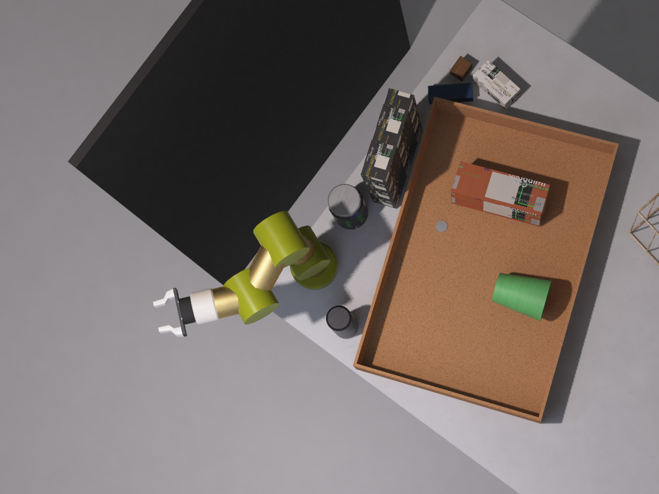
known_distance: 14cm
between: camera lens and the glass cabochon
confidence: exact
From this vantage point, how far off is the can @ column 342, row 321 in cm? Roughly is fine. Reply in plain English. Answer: The range from the camera to the can @ column 342, row 321 is 287cm.
